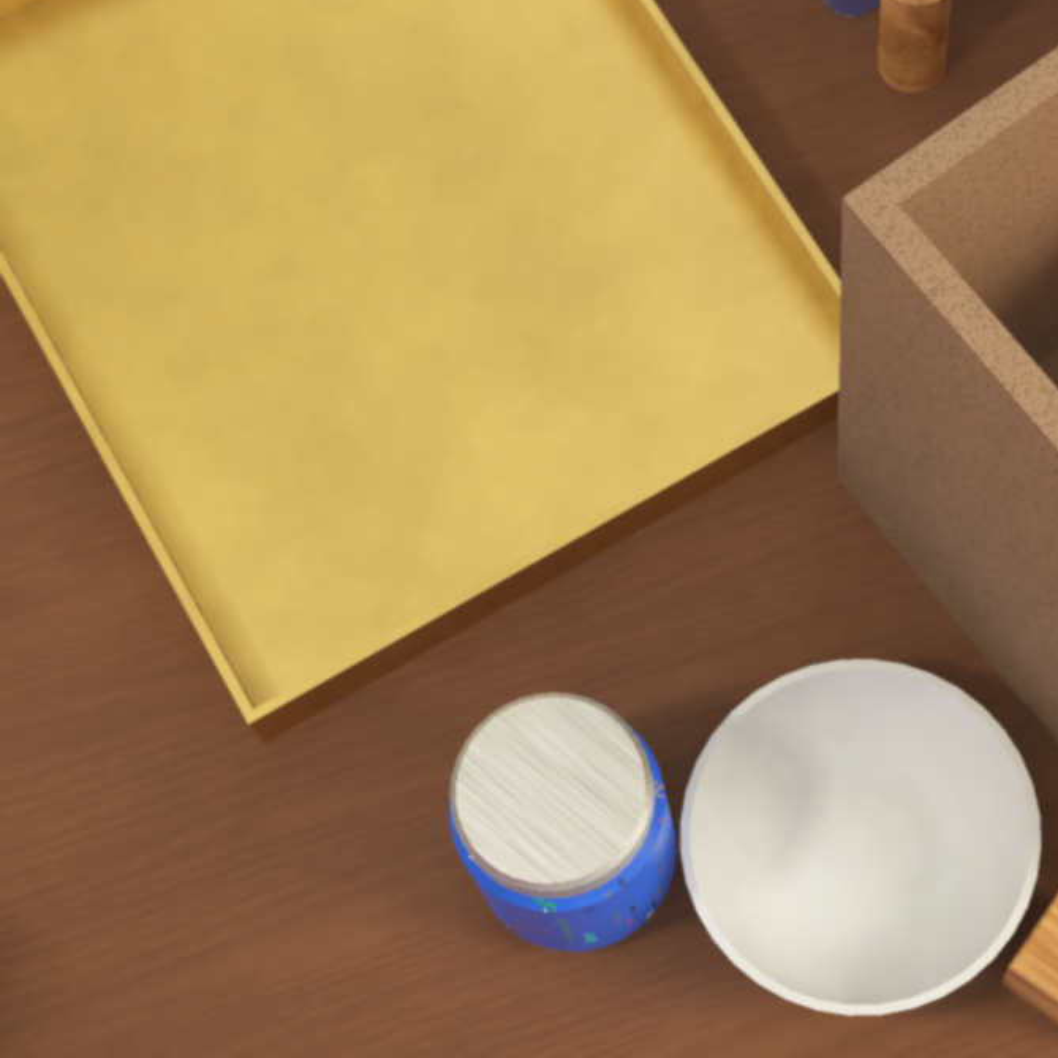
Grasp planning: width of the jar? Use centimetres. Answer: Around 6.2 cm
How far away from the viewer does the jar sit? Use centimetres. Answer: Around 78.4 cm
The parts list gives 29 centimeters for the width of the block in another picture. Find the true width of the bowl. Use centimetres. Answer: Around 11.3 cm
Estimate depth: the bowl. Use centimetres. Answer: Around 87.3 cm
